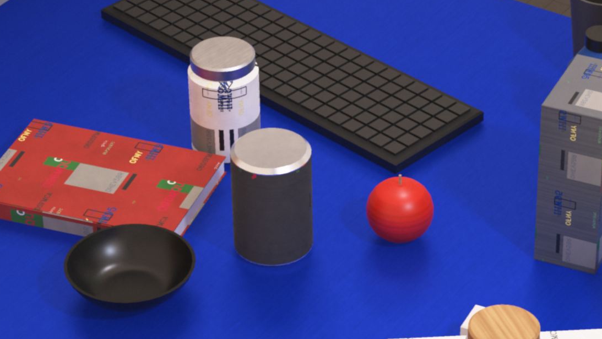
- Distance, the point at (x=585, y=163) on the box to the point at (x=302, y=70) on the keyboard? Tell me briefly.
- Roughly 0.43 metres in a straight line.
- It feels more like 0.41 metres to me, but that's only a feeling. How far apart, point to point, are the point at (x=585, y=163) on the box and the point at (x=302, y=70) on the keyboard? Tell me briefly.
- About 0.43 metres, straight-line.
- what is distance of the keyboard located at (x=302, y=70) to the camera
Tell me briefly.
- The keyboard located at (x=302, y=70) sits about 2.39 metres away.
